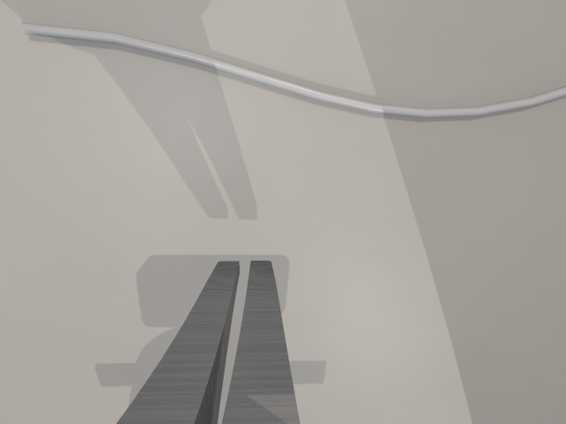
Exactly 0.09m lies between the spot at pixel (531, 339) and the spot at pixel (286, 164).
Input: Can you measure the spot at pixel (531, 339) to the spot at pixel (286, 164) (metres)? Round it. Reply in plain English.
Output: I'll go with the given 0.09m.
